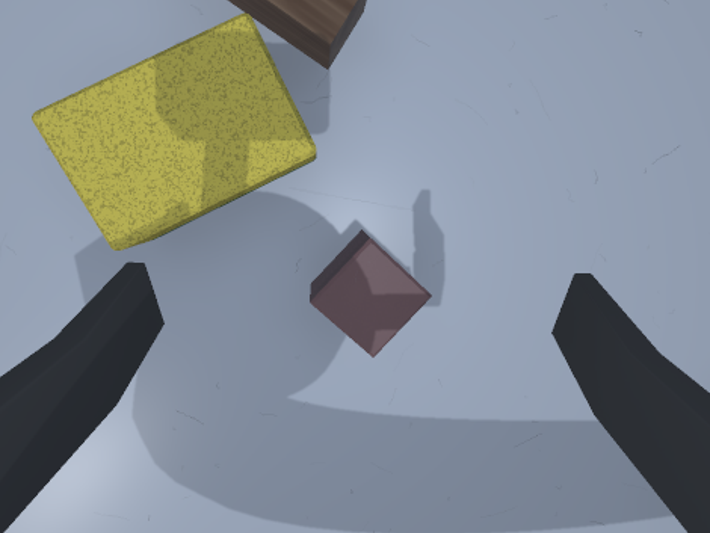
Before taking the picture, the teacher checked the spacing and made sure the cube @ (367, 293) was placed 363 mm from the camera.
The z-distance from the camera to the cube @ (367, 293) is 363 mm.
